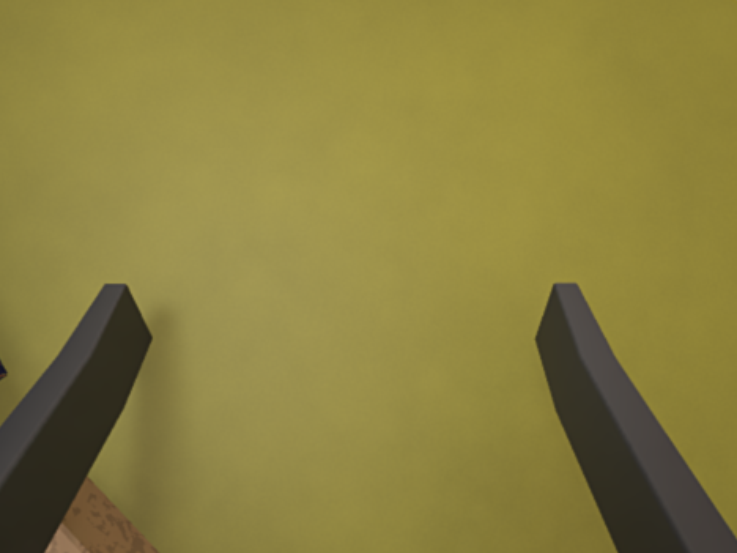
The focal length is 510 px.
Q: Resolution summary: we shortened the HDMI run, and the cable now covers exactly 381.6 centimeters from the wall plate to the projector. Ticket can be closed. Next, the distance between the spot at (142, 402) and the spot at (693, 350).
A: 15.8 centimeters
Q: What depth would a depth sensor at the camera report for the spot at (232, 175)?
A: 15.2 centimeters
